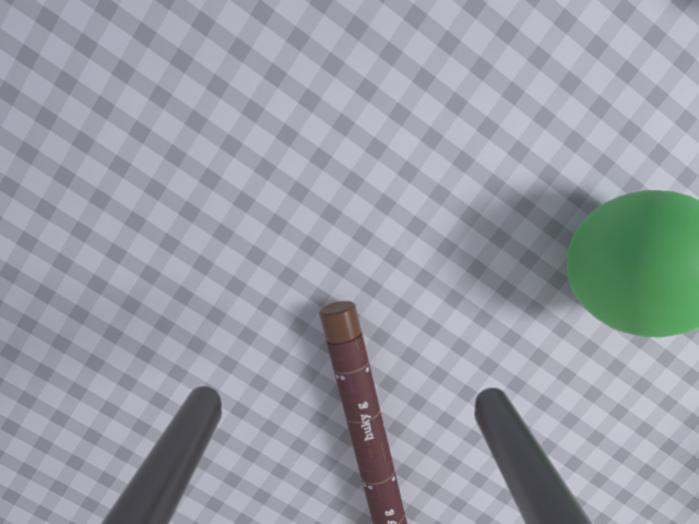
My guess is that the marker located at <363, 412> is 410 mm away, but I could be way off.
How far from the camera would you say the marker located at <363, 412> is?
202 mm
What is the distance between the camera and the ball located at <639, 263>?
156 mm
